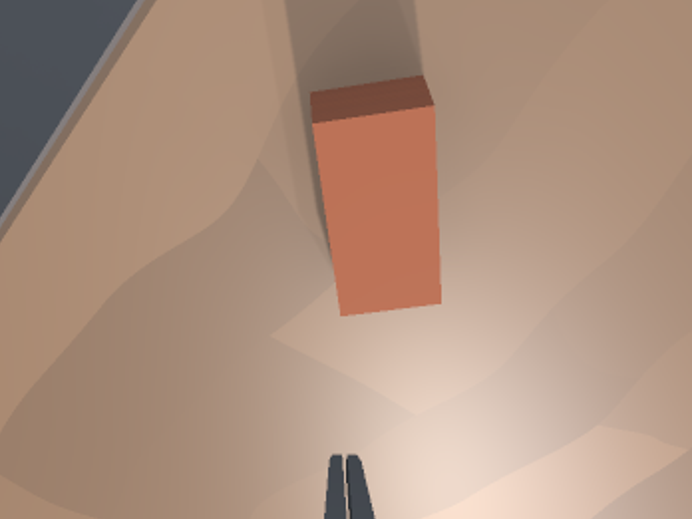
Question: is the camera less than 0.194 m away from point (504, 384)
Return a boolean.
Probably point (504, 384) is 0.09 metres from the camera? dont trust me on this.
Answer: False

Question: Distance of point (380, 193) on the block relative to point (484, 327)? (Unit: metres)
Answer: 0.072 m

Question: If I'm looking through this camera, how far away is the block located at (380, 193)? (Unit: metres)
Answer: 0.188 m

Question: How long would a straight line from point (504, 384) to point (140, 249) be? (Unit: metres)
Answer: 0.126 m

